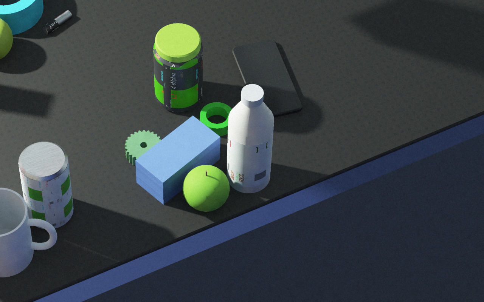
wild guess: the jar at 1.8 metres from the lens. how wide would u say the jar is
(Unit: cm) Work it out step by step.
Distance from the camera ~ 214.5 cm
Edges: (154, 67), (202, 67)
Size in pixels = 202 - 154 = 48 px
Focal length ~ 1500 px
True size = distance from the camera * size in pixels / focal length = 214.5 * 48 / 1500 = 6.9 cm
